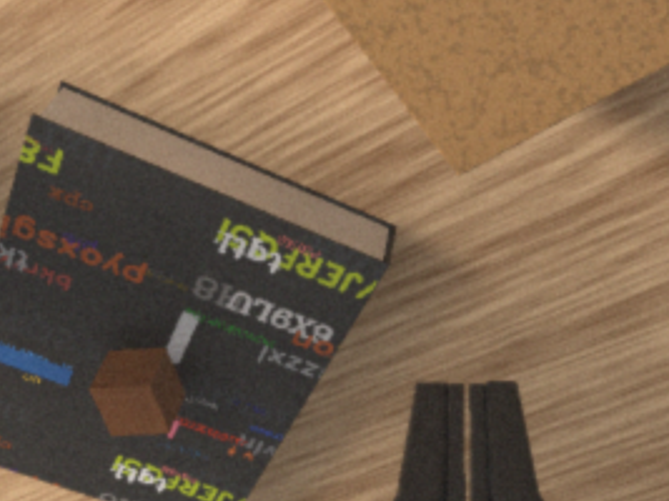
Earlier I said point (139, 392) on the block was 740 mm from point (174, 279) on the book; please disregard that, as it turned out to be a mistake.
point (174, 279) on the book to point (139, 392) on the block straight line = 48 mm
